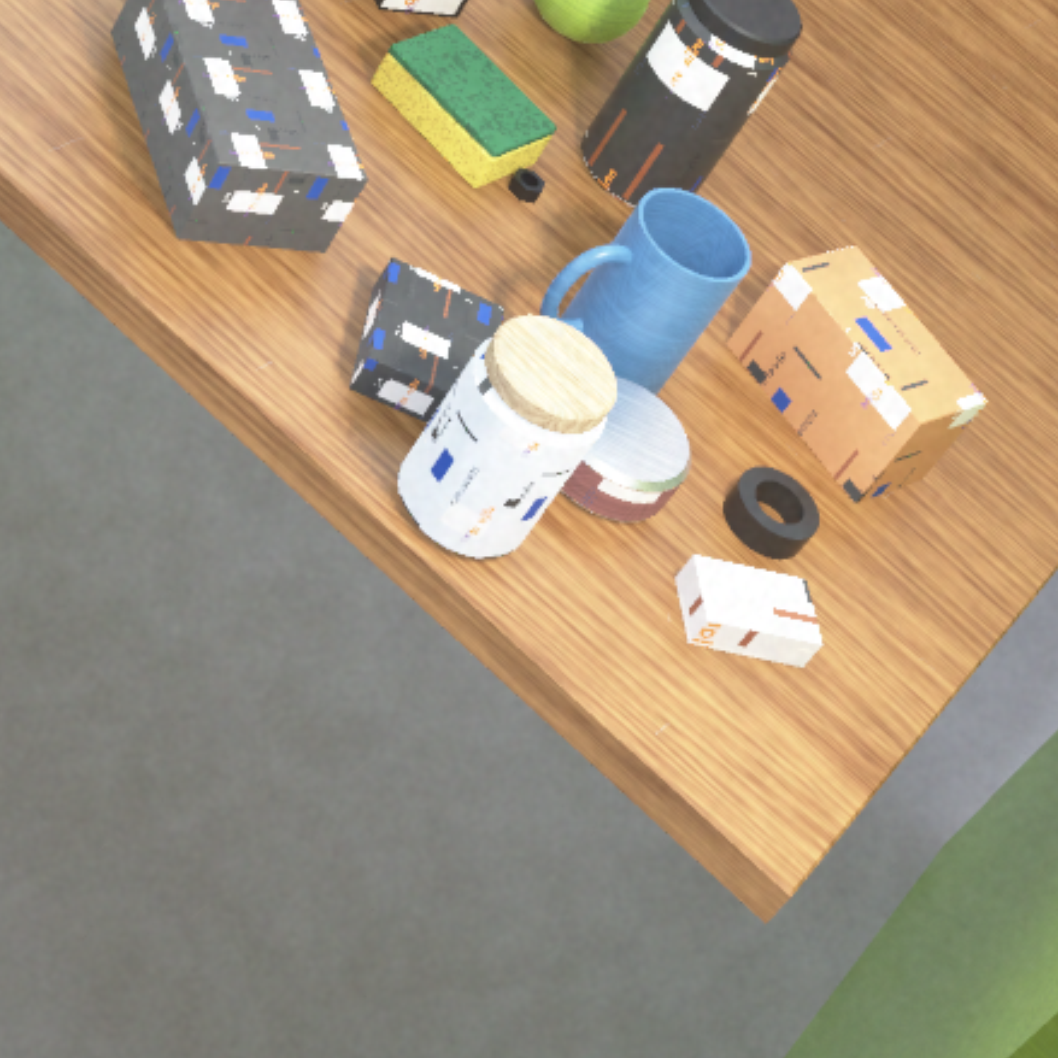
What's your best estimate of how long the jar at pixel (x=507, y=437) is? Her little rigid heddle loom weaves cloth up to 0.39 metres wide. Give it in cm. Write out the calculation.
Distance from the camera ≈ 143.0 cm
Edge pixels: (439, 541), (577, 334)
Span in the image = √((577 − 439)² + (541 − 334)²) = 249 px
Focal length ≈ 2750 px
Physical span = distance from the camera × span in the image ÷ focal length = 143.0 × 249 ÷ 2750 = 12.9 cm
